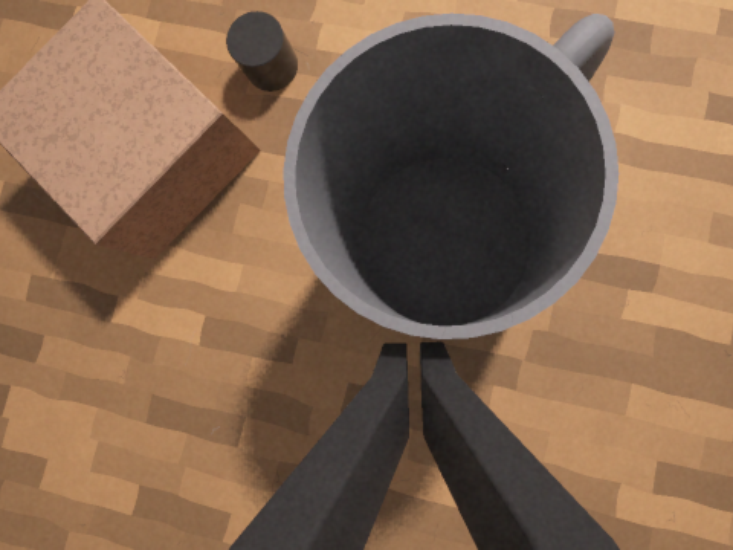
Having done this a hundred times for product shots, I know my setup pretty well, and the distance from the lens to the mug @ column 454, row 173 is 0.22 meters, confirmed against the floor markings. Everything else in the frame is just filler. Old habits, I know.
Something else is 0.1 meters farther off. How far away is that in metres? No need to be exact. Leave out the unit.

0.32

